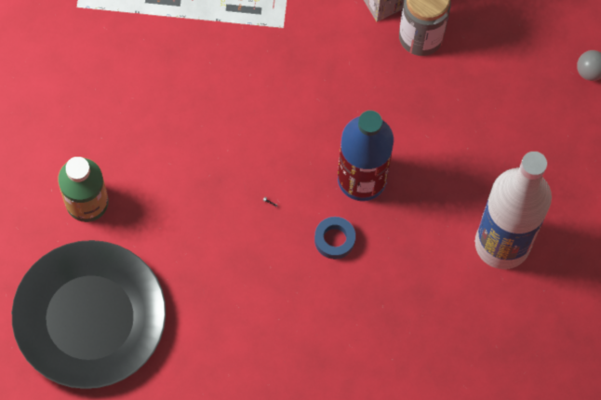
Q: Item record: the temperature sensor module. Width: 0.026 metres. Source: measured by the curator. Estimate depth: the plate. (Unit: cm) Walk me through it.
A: Physical size ≈ 20.5 cm
Edge pixels: (34, 368), (142, 260)
Size in pixels = √((142 - 34)² + (368 - 260)²) = 153 px
Focal length ≈ 1780 px
Depth = focal length × physical size / size in pixels = 1780 × 20.5 / 153 = 238.5 cm
